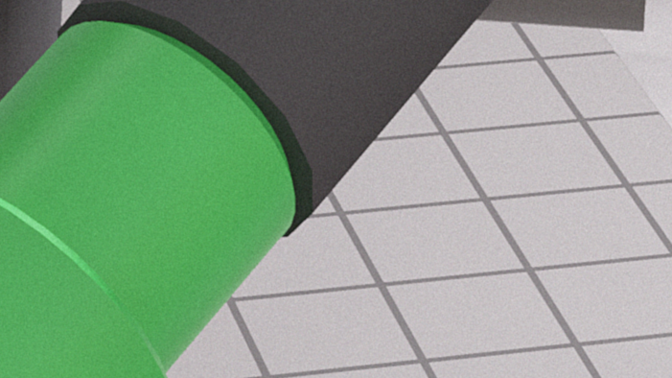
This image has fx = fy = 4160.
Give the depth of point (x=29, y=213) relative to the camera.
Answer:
Estimated at 57.3 centimeters.
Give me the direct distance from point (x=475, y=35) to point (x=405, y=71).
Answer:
I'd say 73.7 centimeters.
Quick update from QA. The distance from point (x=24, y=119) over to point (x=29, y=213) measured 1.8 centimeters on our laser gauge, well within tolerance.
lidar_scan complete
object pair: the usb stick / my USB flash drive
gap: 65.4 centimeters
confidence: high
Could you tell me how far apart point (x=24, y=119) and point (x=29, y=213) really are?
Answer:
Straight line: 1.8 centimeters.
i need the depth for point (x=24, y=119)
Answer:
The camera is 57.7 centimeters from point (x=24, y=119).
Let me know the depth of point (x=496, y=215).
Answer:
121.9 centimeters.
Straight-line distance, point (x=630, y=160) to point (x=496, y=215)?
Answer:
5.6 centimeters
